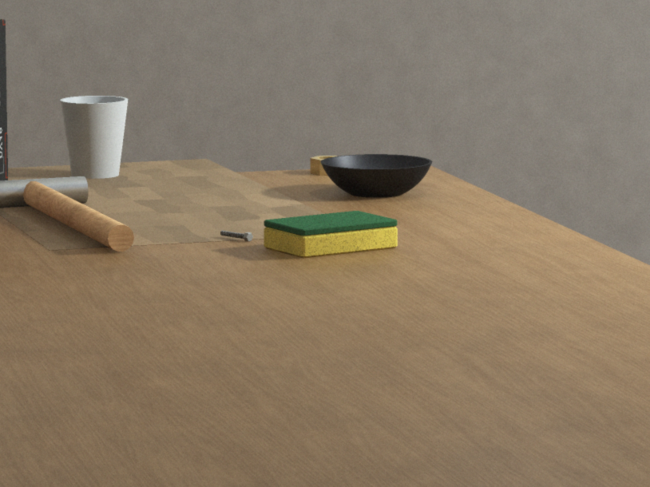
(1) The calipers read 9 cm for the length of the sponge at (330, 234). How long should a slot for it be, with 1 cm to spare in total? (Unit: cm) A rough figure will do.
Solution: 10 cm.
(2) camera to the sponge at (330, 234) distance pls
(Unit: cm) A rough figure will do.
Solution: Approximately 197 cm.
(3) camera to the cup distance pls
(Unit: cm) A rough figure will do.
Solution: Approximately 233 cm.
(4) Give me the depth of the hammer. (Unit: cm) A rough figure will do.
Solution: Approximately 210 cm.
